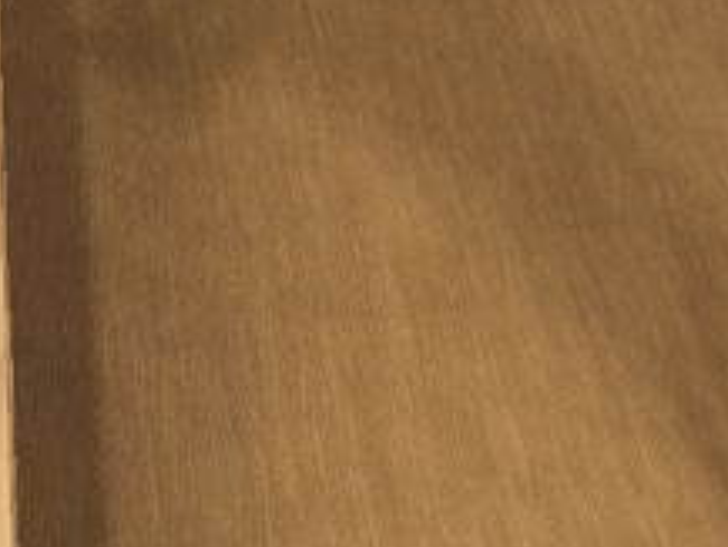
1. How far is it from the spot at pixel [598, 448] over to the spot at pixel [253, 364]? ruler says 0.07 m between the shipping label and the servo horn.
0.36 m
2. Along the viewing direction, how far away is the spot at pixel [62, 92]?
1.45 m
